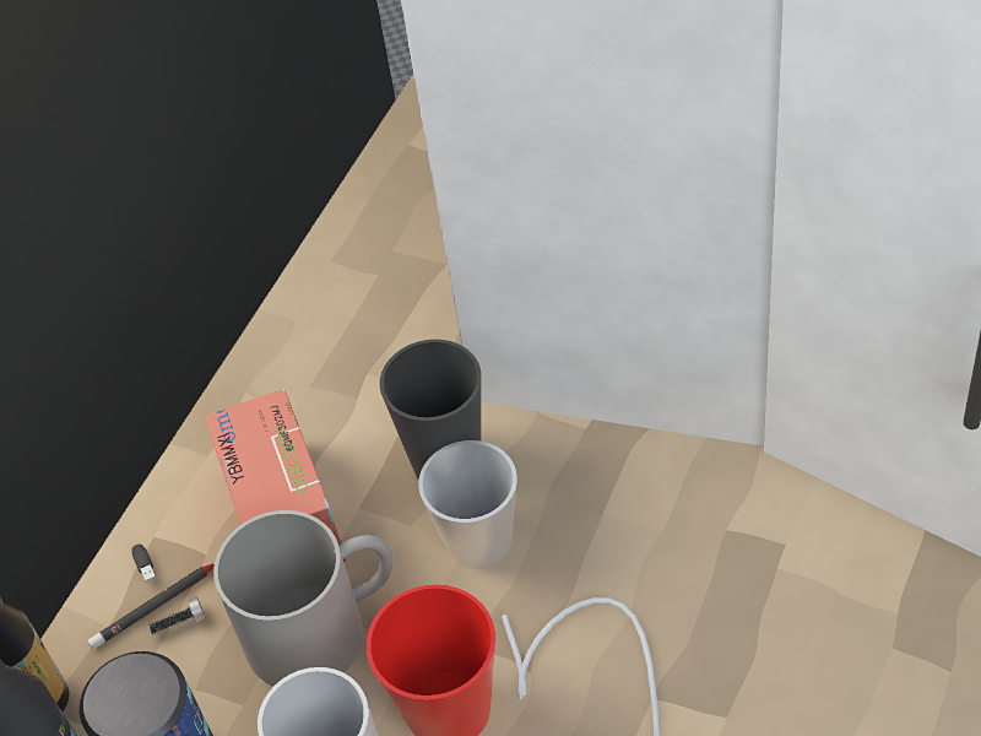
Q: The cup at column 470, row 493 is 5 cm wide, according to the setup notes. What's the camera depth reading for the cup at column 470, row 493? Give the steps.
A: Real size ≈ 5.0 cm (as stated)
Edge pixels: (422, 500), (514, 507)
Apparent size = √((514 − 422)² + (507 − 500)²) = 92 px
Focal length ≈ 1760 px
Depth = focal length × real size / apparent size = 1760 × 5.0 / 92 = 95.7 cm
